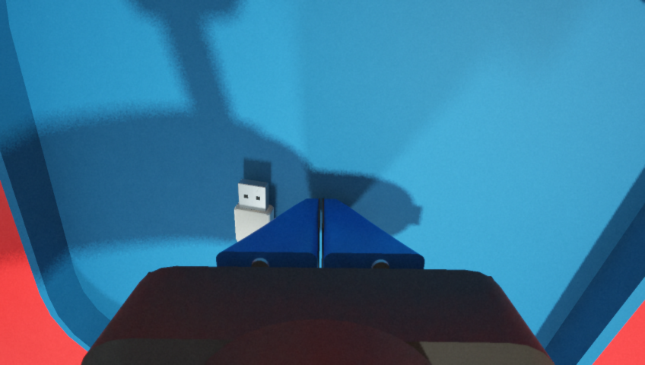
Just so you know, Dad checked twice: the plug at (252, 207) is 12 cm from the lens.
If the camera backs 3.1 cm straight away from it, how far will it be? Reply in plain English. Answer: That comes to 15.1 cm.
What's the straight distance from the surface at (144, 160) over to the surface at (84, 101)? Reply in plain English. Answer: Taking depth into account, the surface at (144, 160) and the surface at (84, 101) are 2.5 cm apart.
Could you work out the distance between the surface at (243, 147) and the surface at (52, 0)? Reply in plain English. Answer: The segment joining the surface at (243, 147) and the surface at (52, 0) has a length of 6.7 cm.
